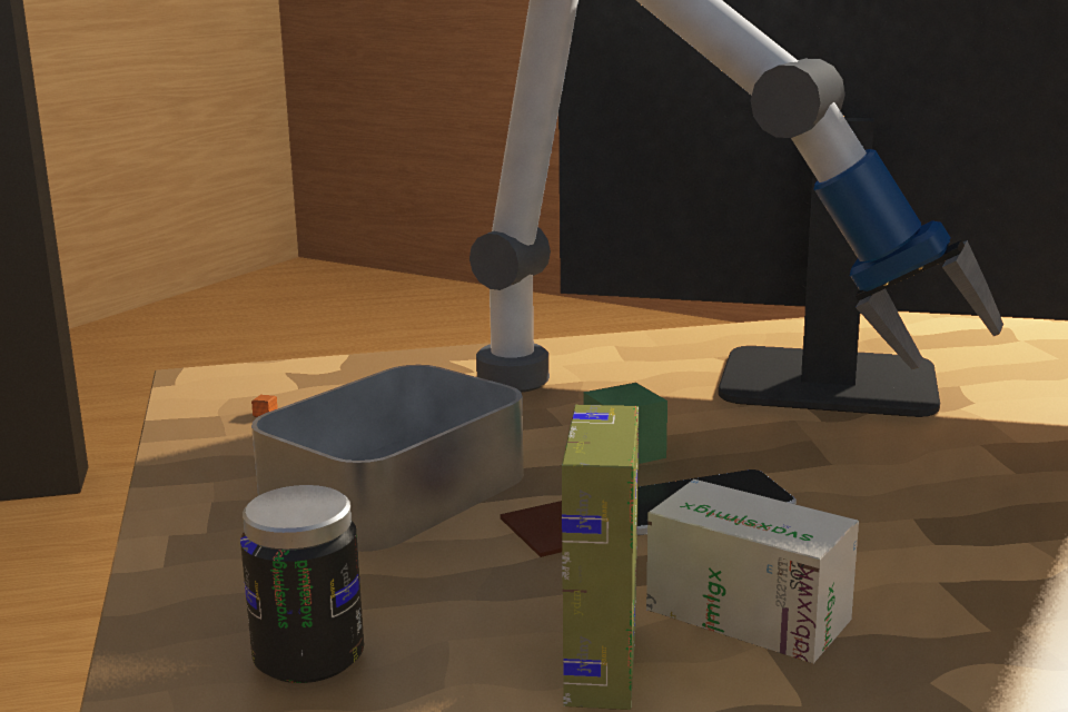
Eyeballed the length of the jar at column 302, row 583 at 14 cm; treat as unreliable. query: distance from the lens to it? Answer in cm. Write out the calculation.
Real span ≈ 12.4 cm
Opposite edges: (295, 486), (308, 682)
Span in the image = √((308 − 295)² + (682 − 486)²) = 196 px
Focal length ≈ 1230 px
Distance from the camera = focal length × real span ÷ span in the image = 1230 × 12.4 ÷ 196 = 77.8 cm
